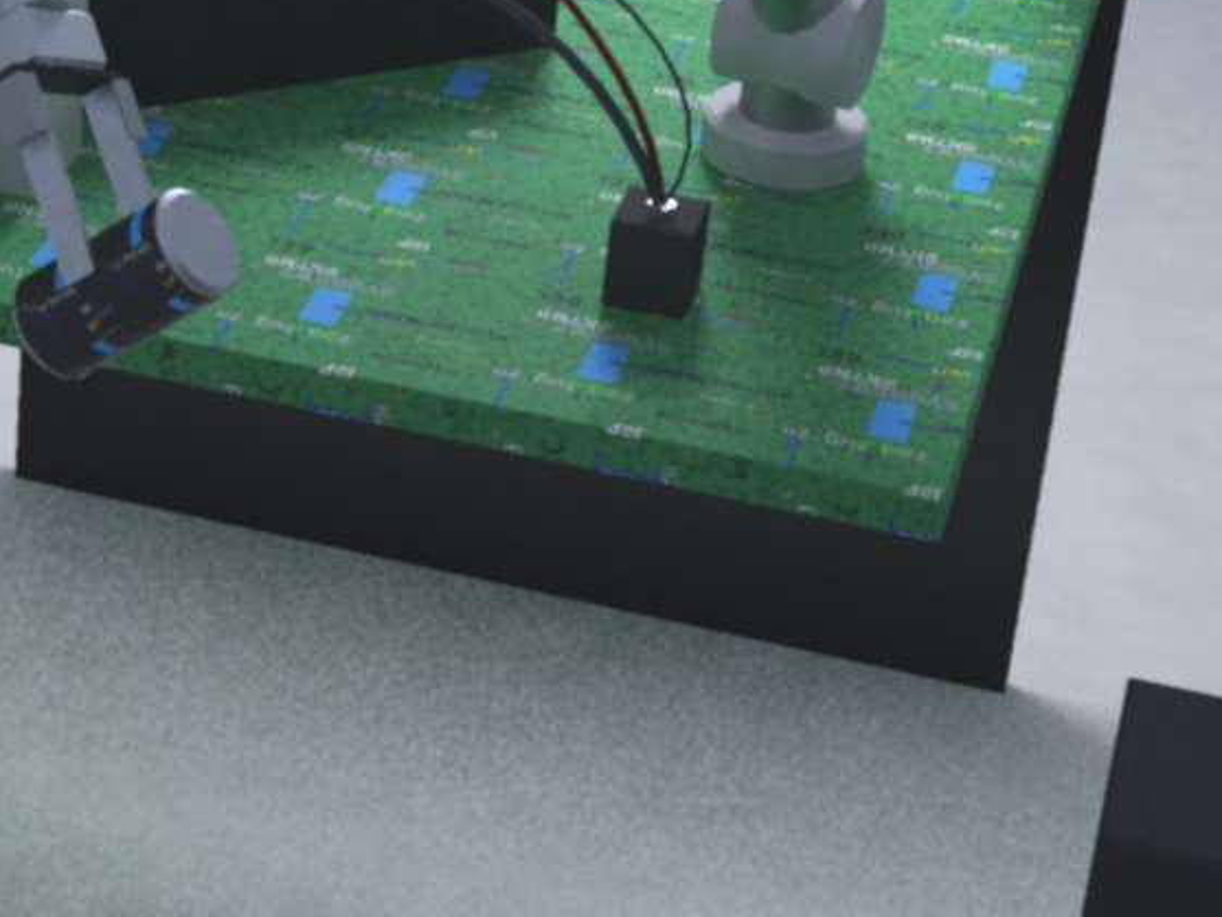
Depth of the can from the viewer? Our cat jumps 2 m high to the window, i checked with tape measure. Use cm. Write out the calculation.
True span ≈ 13.2 cm
Edge pixels: (25, 341), (227, 226)
Apparent span = √((227 - 25)² + (341 - 226)²) = 232 px
Focal length ≈ 3940 px
Distance from the camera = focal length × true span / apparent span = 3940 × 13.2 / 232 = 224.2 cm
